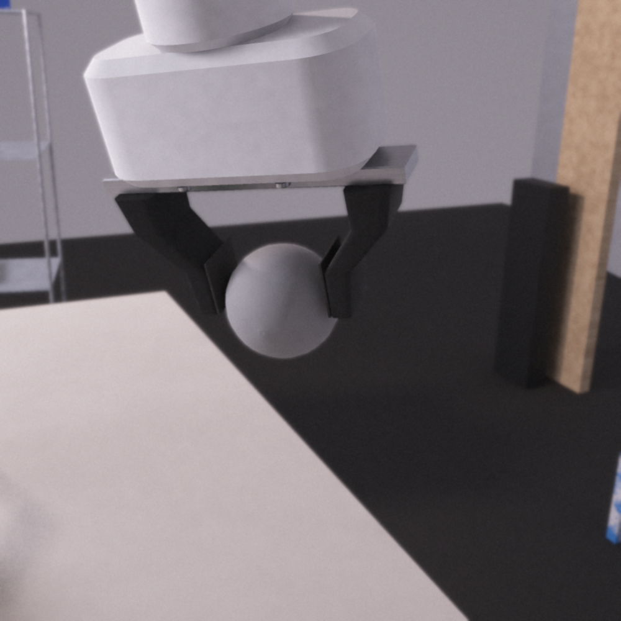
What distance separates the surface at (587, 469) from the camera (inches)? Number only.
91.5
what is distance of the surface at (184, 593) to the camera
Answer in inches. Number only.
16.2
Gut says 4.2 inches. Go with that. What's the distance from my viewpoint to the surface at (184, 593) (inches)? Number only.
16.2
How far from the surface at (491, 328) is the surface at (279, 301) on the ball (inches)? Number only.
129
